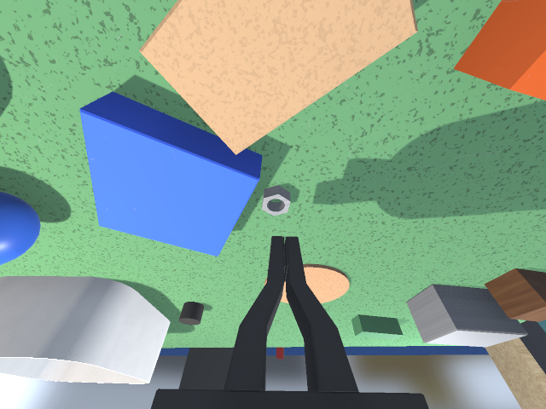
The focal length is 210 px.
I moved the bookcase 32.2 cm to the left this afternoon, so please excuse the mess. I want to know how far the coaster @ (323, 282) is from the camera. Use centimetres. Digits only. 24.3
